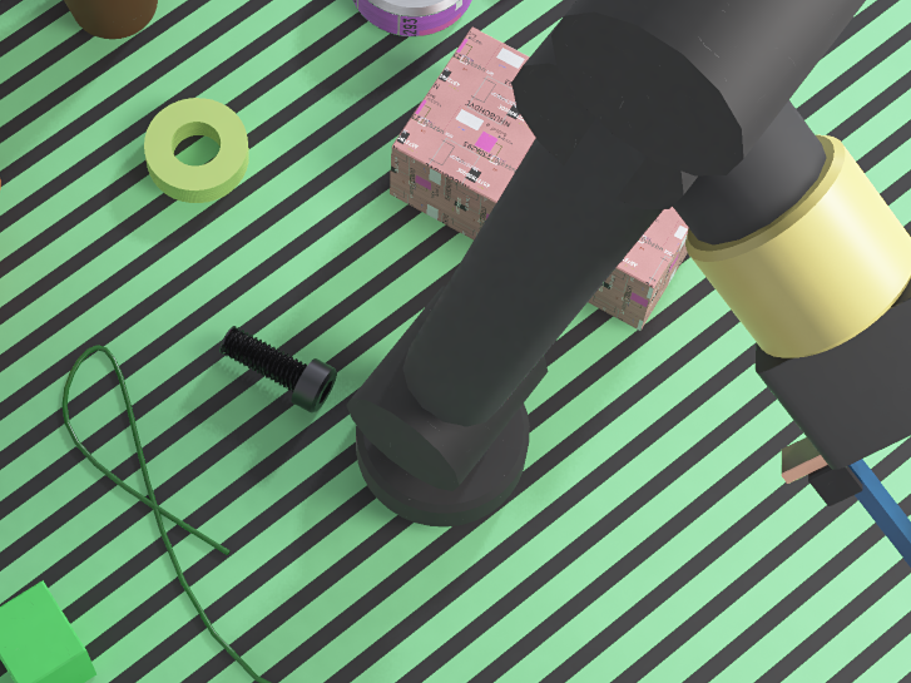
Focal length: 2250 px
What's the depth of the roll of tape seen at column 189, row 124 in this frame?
1.45 meters.
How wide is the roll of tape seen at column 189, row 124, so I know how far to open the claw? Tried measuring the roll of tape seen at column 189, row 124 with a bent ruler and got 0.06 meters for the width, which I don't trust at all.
0.07 meters.
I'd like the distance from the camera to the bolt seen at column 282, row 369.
1.37 meters.
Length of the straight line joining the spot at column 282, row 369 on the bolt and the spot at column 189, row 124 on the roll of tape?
0.18 meters.
